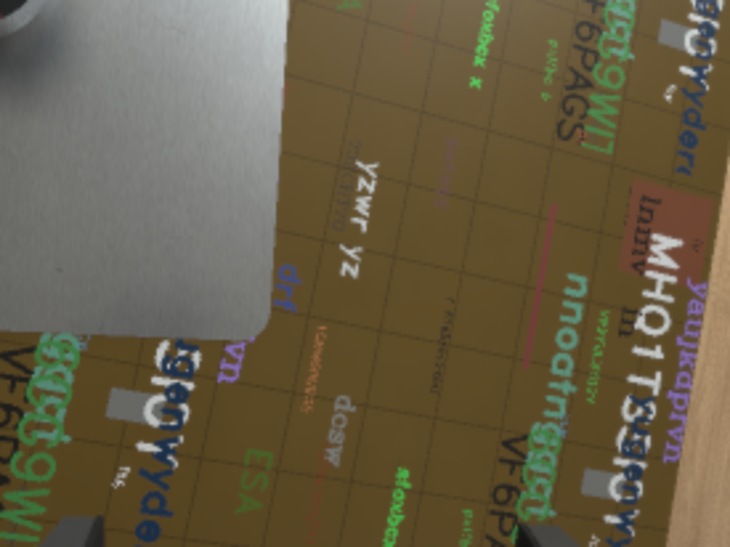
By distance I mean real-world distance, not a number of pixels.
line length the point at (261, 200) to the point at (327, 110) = 5 cm
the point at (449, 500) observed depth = 30 cm
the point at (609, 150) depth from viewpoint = 34 cm
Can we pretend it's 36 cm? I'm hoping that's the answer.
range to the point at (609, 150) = 34 cm
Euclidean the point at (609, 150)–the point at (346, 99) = 14 cm
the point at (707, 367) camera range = 116 cm
